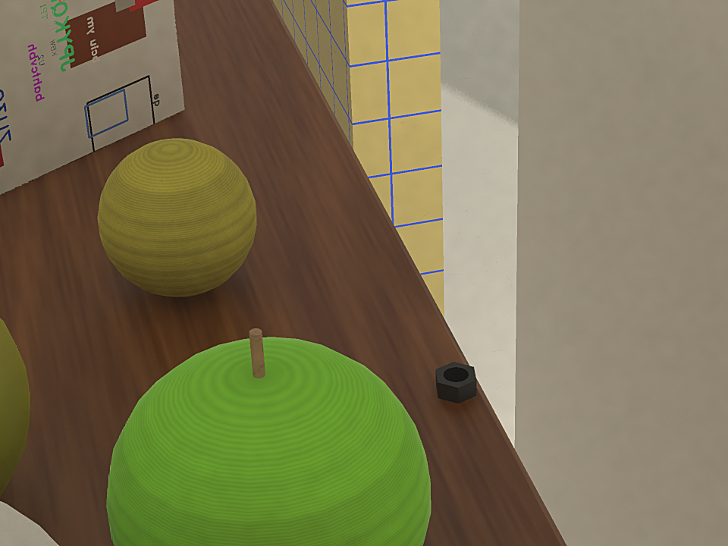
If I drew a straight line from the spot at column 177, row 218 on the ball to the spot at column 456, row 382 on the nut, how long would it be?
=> 84mm
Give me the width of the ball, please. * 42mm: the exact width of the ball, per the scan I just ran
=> 42mm
